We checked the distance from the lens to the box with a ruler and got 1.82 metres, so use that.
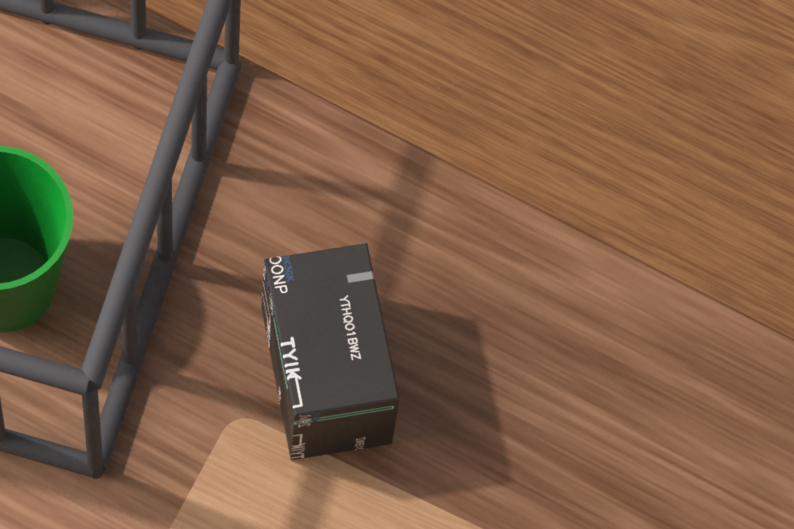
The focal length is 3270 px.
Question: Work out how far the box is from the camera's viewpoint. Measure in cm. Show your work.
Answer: Depth = 182.0 cm (your figure)
Answer: 182.0 cm
